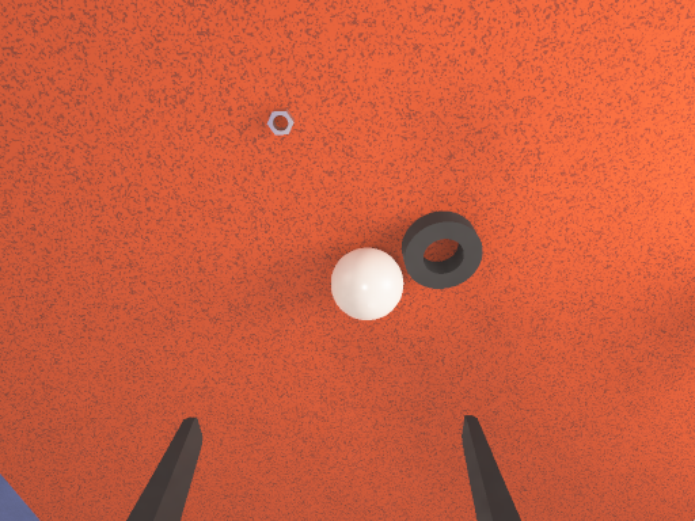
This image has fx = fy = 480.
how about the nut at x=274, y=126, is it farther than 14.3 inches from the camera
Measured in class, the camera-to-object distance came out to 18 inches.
yes
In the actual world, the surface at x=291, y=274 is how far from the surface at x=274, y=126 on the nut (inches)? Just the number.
6.8
